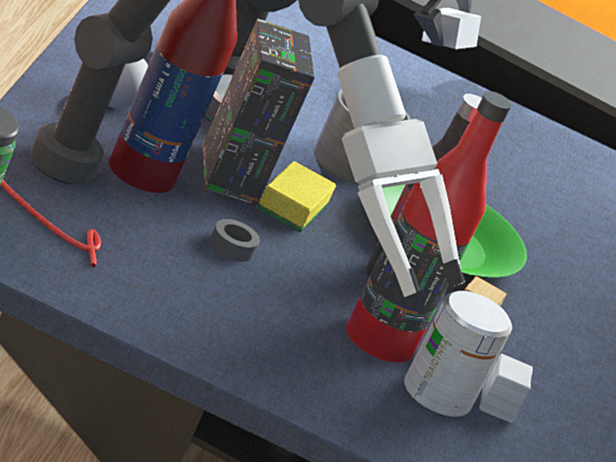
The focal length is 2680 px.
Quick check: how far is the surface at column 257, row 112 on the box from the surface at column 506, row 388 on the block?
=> Just about 41 cm.
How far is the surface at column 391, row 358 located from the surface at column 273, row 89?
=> roughly 32 cm
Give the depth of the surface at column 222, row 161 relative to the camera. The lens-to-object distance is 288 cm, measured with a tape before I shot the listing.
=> Using the given value, 288 cm.
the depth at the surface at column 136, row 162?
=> Depth: 283 cm.
